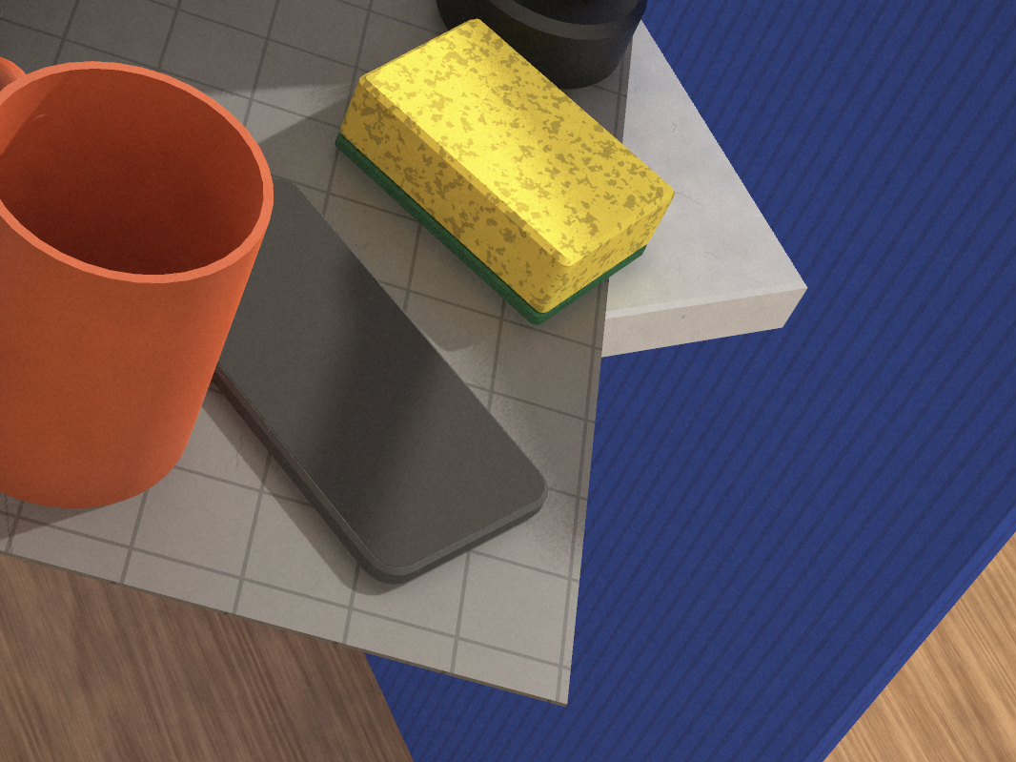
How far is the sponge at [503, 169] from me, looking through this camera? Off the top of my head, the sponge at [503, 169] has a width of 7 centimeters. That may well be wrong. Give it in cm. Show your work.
Real span ~ 7.4 cm
Edges: (436, 237), (565, 95)
Span in pixels = sqrt((565 - 436)**2 + (237 - 95)**2) = 192 px
Focal length ~ 2280 px
Depth = focal length * real span / span in pixels = 2280 * 7.4 / 192 = 87.9 cm
